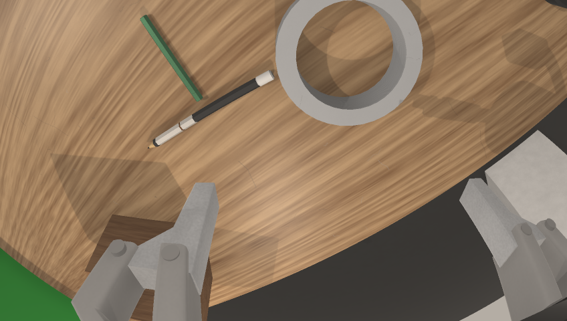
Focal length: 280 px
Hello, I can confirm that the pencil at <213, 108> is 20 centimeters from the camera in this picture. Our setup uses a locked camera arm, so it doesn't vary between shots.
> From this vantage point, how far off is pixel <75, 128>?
20.9 centimeters.
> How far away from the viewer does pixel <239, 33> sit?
17.6 centimeters.
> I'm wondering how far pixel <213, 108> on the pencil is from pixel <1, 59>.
23.8 centimeters
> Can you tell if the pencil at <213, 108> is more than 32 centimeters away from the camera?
nope
